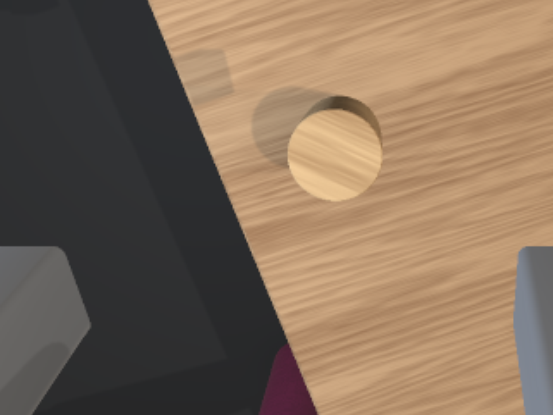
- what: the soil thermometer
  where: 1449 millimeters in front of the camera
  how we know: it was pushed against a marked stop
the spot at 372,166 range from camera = 263 millimeters
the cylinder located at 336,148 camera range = 263 millimeters
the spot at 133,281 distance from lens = 1121 millimeters
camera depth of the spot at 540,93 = 287 millimeters
